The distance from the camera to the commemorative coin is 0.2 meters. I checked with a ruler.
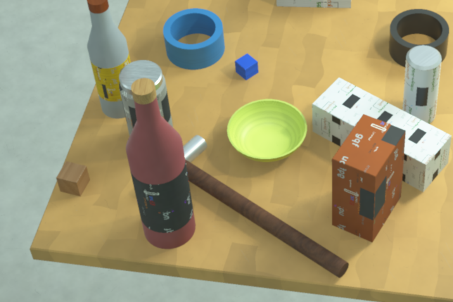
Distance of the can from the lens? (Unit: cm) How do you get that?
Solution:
Physical span ≈ 5.3 cm
Endpoints: (404, 82), (438, 85)
Apparent span = √((438 − 404)² + (85 − 82)²) = 34 px
Focal length ≈ 1070 px
Distance from the camera = focal length × physical span ÷ apparent span = 1070 × 5.3 ÷ 34 = 166.8 cm
